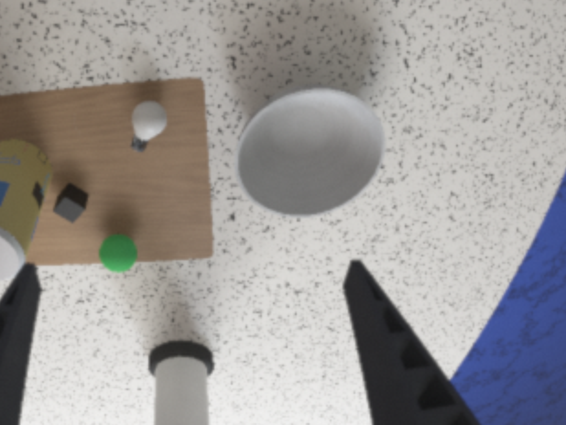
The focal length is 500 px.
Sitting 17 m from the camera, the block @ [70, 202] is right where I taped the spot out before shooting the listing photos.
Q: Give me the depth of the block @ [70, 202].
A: About 17.2 inches, going by the photo. Is 17 m a typo?
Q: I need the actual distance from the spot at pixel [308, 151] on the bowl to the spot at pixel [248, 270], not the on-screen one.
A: Looks like 6.7 inches.
